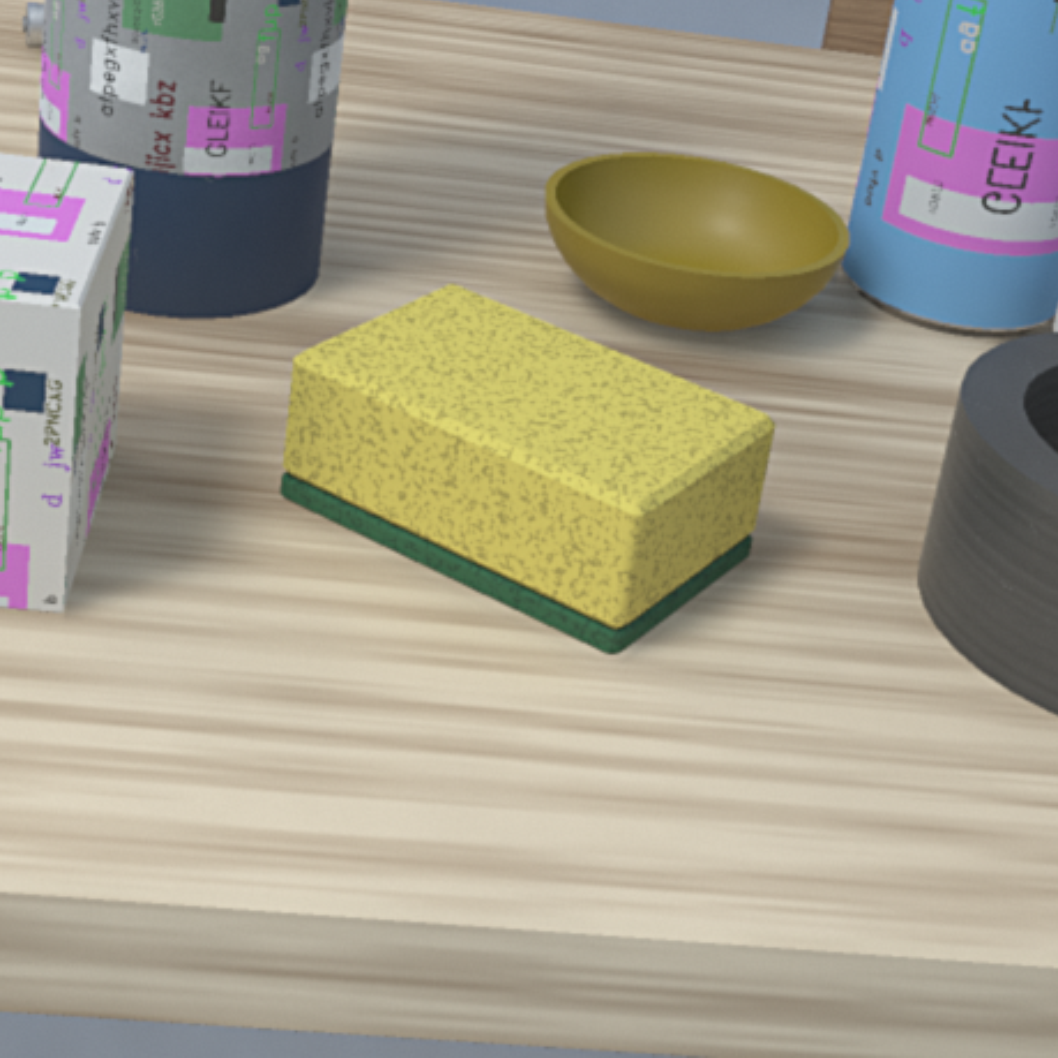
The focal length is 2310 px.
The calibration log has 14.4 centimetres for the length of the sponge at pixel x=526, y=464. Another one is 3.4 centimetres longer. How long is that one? 17.8 centimetres
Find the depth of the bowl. Approx. 90.1 centimetres
